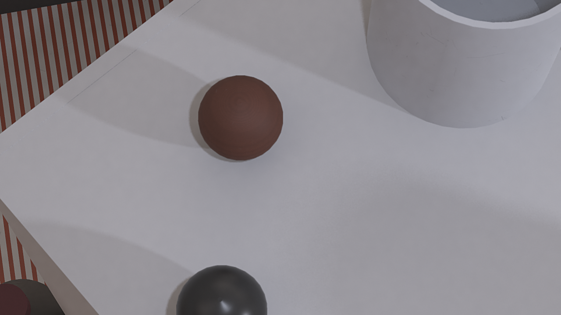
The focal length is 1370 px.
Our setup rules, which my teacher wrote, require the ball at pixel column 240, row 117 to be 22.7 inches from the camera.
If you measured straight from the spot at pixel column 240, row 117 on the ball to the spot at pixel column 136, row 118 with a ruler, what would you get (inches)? 2.6 inches
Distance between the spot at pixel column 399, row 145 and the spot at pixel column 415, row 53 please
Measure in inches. 2.6 inches
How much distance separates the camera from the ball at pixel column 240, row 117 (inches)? 24.4 inches
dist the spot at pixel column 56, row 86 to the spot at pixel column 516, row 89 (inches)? 23.4 inches
